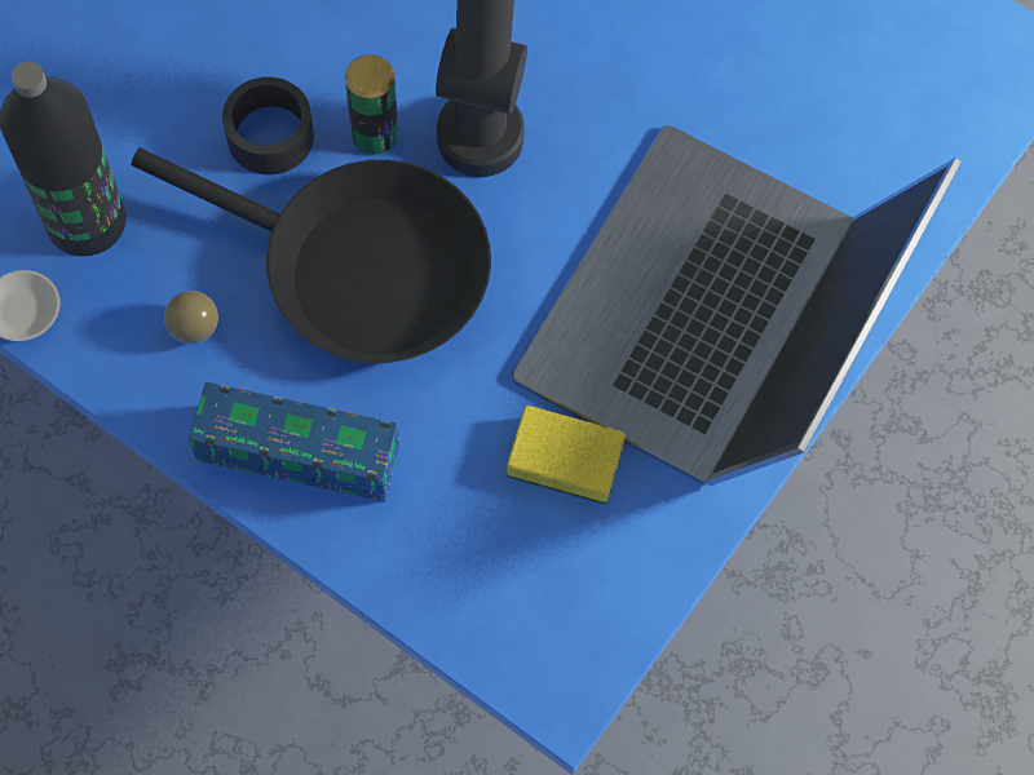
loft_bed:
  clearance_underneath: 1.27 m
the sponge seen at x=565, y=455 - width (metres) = 0.08
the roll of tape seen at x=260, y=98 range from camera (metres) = 2.19
